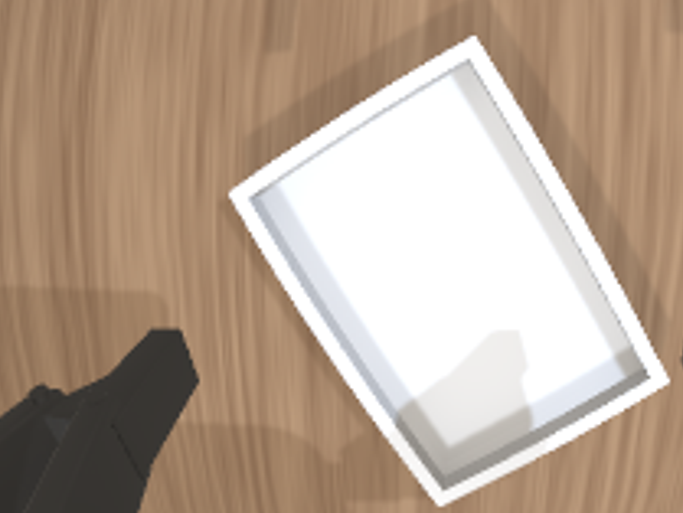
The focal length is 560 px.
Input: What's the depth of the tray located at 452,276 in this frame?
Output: about 0.163 m
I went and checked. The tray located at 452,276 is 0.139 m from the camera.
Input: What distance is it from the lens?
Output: 0.139 m
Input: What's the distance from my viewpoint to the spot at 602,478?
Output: about 0.142 m
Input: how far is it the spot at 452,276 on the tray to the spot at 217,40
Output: about 0.09 m
